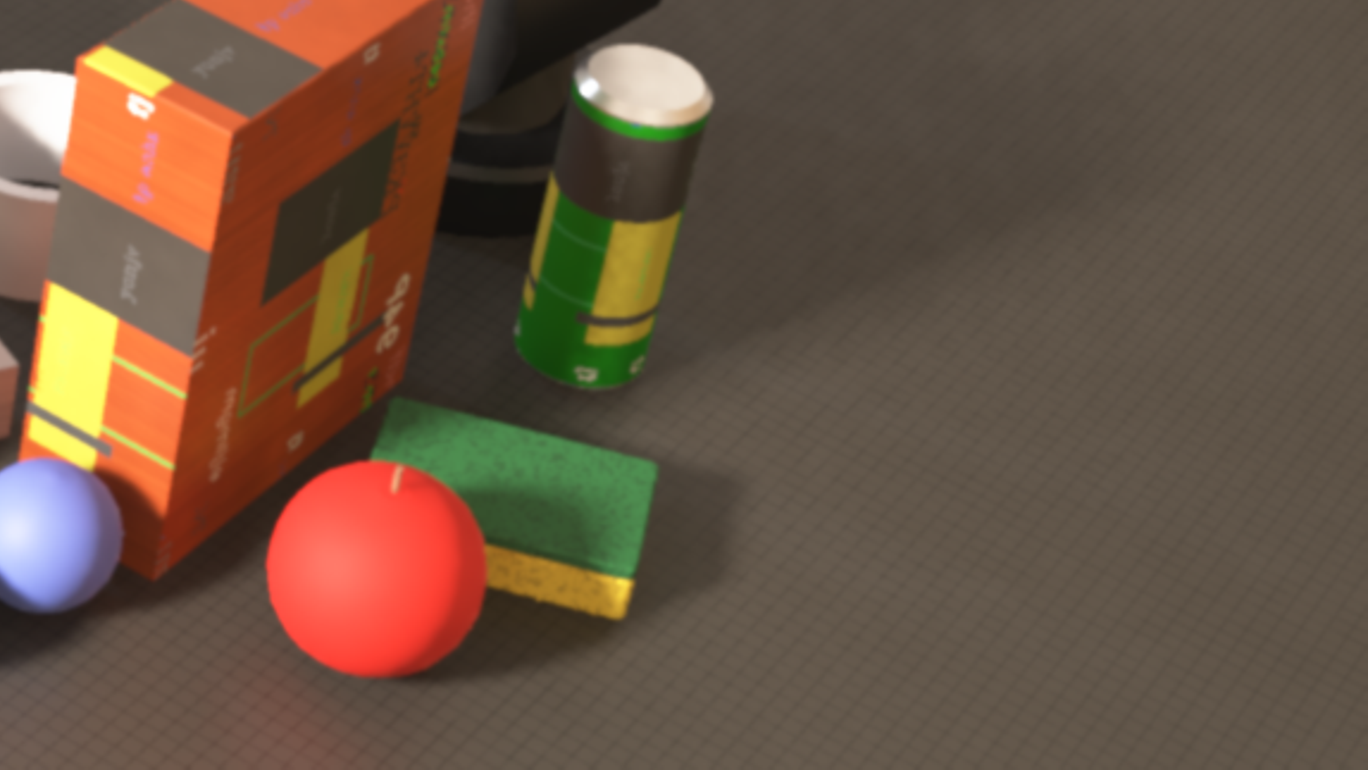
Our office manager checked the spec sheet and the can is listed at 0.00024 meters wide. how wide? 0.00024 meters can't be right. It looks like about 0.05 meters.
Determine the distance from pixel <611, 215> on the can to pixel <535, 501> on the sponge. roughly 0.12 meters
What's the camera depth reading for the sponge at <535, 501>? roughly 1.38 meters
